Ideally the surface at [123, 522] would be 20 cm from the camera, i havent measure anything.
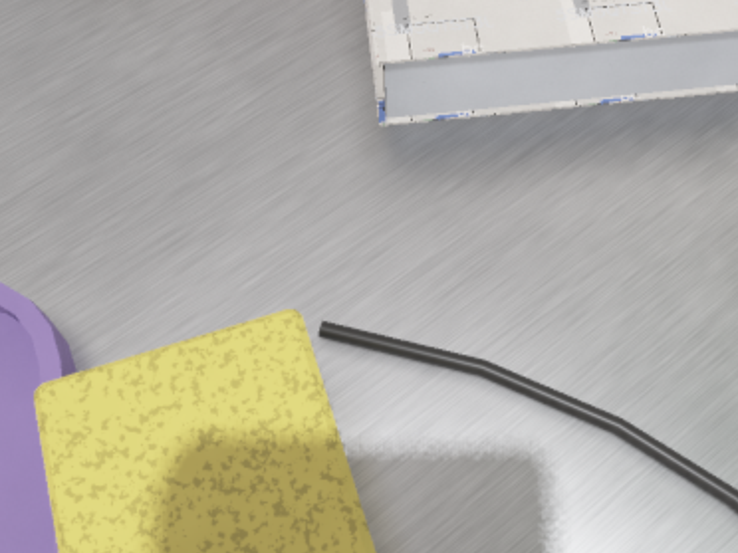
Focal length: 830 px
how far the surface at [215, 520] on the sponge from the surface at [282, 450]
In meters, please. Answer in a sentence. In the real scene, the surface at [215, 520] on the sponge and the surface at [282, 450] are separated by 0.02 metres, point to point.
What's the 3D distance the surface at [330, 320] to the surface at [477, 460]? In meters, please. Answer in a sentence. A string stretched from the surface at [330, 320] to the surface at [477, 460] would measure 0.057 metres.
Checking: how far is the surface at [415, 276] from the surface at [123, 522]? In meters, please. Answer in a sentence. In the real scene, the surface at [415, 276] and the surface at [123, 522] are separated by 0.106 metres, point to point.
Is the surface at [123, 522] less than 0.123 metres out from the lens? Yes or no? No.
